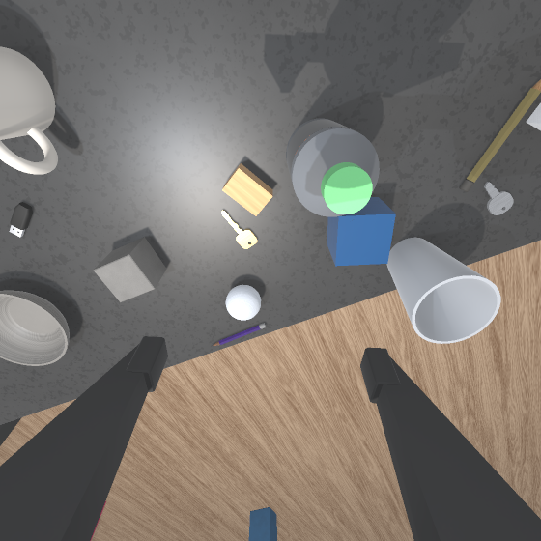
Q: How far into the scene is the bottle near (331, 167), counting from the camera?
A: 195 mm
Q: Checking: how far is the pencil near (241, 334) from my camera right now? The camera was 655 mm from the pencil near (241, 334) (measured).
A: 655 mm
